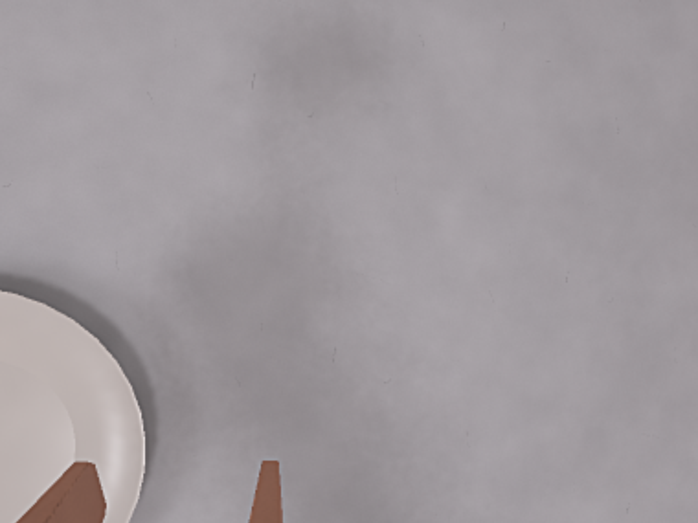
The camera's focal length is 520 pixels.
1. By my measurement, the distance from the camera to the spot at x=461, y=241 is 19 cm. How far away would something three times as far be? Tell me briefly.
It works out to 57 cm.
